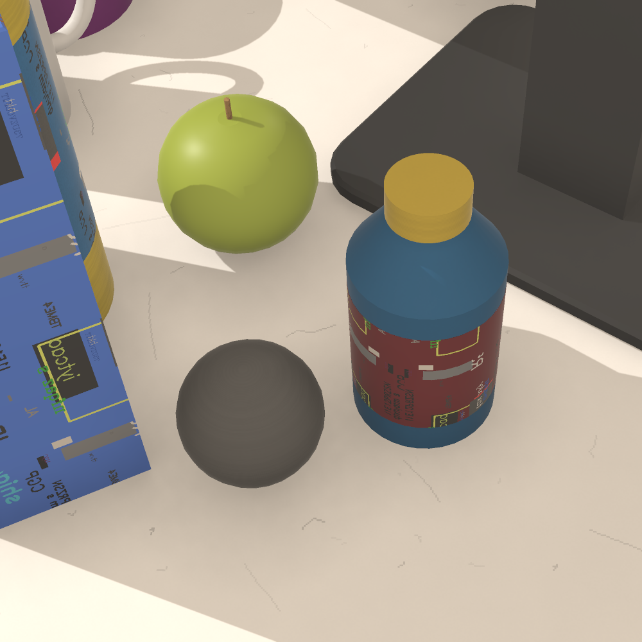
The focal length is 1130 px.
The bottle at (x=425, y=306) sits 38.8 cm from the camera.
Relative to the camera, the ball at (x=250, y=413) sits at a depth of 40.5 cm.
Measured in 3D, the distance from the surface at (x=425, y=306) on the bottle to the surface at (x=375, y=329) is 2.5 cm.
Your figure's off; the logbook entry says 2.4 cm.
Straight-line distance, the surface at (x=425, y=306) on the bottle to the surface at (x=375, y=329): 2.4 cm.
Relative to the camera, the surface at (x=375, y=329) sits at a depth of 38.5 cm.
